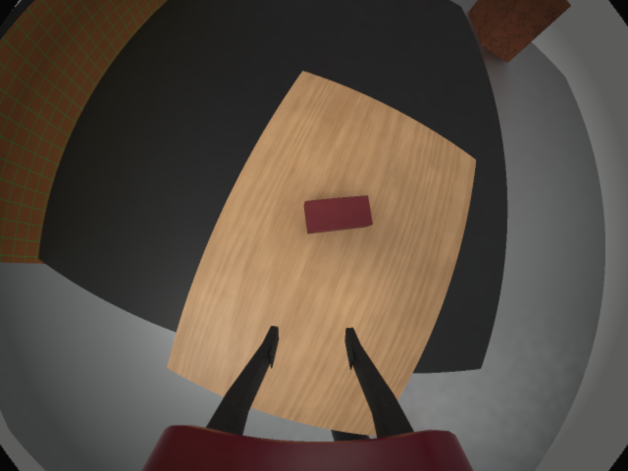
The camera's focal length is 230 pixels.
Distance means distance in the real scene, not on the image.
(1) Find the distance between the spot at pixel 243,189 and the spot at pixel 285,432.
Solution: Measured in 3D, the distance from the spot at pixel 243,189 to the spot at pixel 285,432 is 1311mm.
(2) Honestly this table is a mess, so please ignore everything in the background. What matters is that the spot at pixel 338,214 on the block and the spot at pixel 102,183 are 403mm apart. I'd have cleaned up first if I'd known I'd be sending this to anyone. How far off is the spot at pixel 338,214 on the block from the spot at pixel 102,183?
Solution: A string stretched from the spot at pixel 338,214 on the block to the spot at pixel 102,183 would measure 403mm.
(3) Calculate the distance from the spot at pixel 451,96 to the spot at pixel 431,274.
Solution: A straight line from the spot at pixel 451,96 to the spot at pixel 431,274 would be 369mm long.
